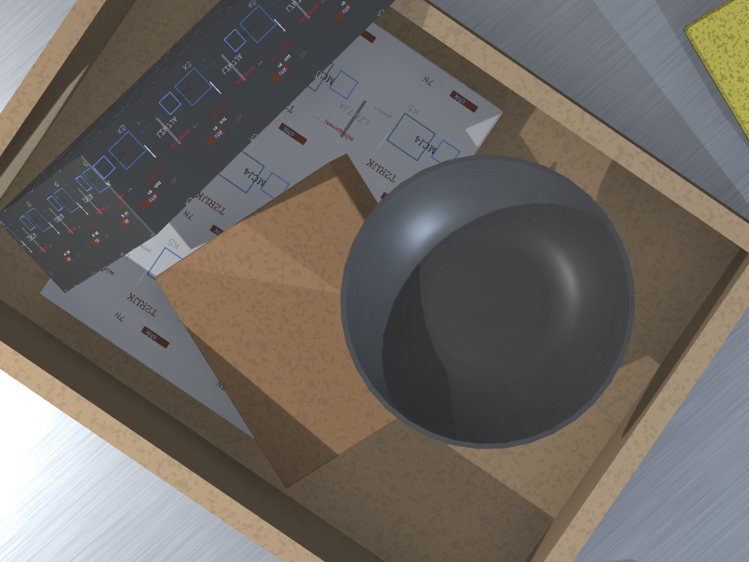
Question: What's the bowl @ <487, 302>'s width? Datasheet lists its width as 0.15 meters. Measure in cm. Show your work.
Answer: True size = 15.0 cm (from the question)
So the width is 15.0 cm.
